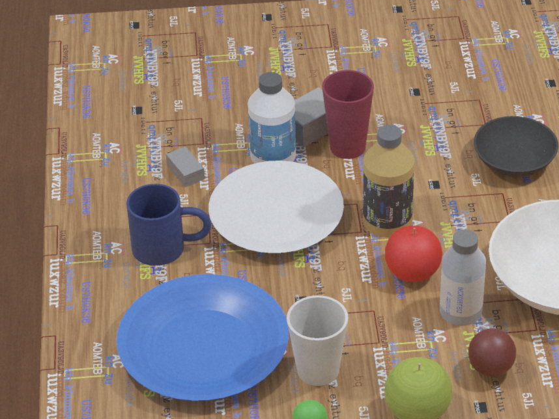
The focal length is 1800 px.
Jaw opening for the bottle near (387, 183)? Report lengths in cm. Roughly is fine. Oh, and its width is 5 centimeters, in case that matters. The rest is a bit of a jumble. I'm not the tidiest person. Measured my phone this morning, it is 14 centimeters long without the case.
5 centimeters

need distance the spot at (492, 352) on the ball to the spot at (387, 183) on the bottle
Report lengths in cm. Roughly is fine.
Roughly 22 centimeters

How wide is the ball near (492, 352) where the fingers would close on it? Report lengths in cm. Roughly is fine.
Roughly 4 centimeters

